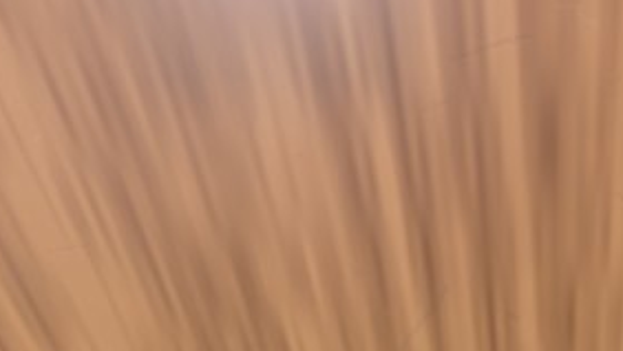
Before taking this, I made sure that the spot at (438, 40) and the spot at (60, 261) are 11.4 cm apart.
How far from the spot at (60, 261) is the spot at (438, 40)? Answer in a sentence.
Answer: The vector from the spot at (438, 40) to the spot at (60, 261) has a length of 11.4 cm.
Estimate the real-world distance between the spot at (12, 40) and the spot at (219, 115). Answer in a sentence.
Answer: Measured point to point, the spot at (12, 40) and the spot at (219, 115) are 5 cm apart.
